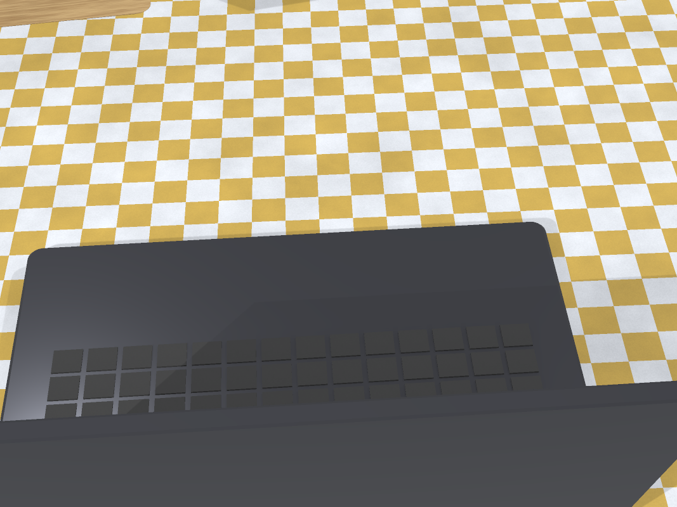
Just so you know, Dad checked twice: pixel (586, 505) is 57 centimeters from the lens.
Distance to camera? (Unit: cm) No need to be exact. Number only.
57
